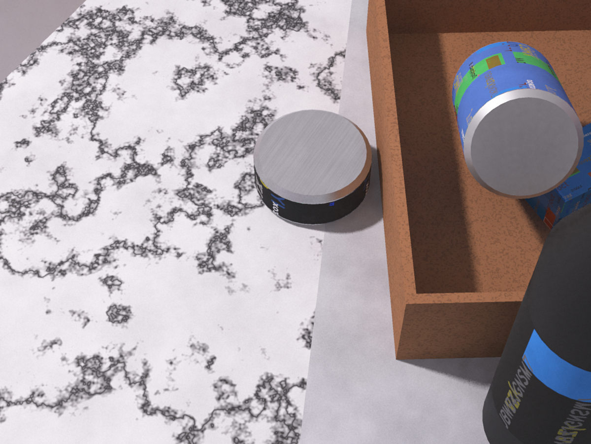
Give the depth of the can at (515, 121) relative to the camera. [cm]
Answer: 61 centimetres
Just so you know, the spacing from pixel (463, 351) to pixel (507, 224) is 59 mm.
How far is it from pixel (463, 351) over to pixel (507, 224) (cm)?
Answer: 5.9 centimetres
